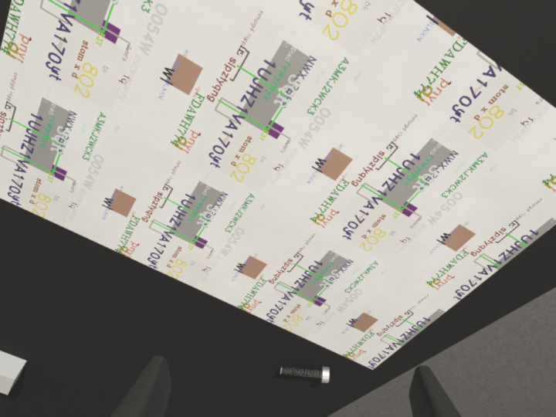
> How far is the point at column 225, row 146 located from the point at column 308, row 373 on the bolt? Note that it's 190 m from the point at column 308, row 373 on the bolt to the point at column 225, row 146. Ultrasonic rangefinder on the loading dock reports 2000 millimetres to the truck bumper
I think there's been a mix-up: it looks like 190 millimetres, not 190 m.
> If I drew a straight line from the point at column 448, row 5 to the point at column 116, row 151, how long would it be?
178 millimetres
